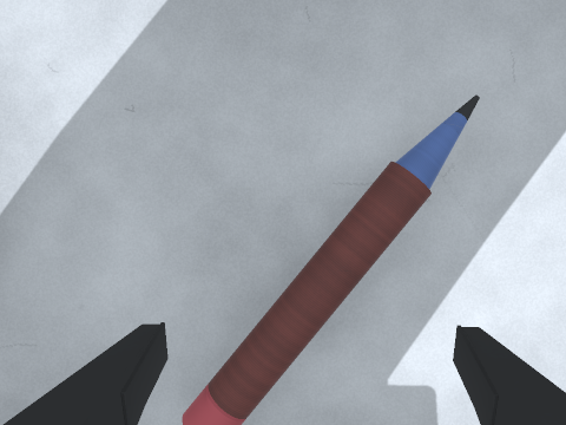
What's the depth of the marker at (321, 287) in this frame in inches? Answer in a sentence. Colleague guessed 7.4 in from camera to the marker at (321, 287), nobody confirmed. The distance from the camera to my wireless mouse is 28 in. Its depth is about 5.6 in.
